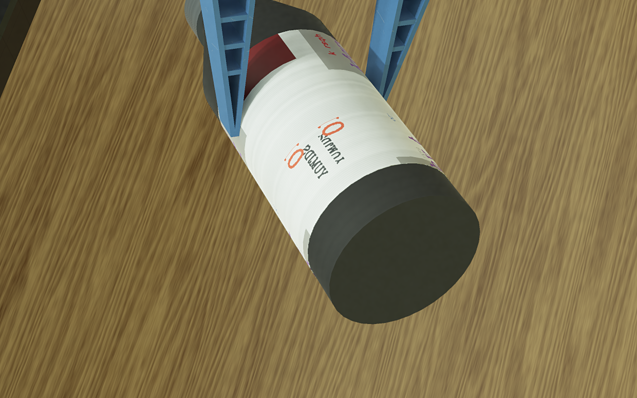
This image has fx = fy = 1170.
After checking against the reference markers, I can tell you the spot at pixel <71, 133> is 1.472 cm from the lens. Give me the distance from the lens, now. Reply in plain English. 1.472 cm can't be right. It looks like about 1.472 metres.
